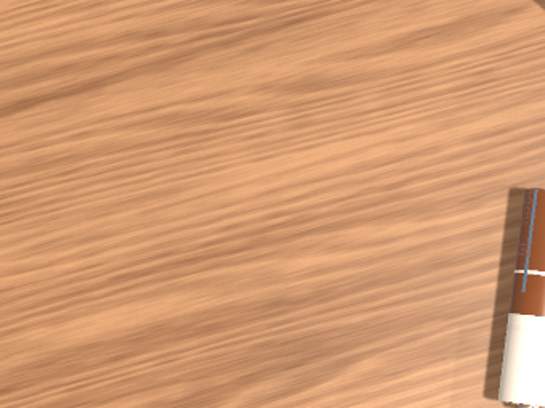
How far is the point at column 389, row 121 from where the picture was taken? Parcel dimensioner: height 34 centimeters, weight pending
Around 41.1 centimeters.
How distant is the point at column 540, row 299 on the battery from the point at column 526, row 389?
Just about 2.1 centimeters.
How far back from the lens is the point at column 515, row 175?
I'd estimate 40.8 centimeters.
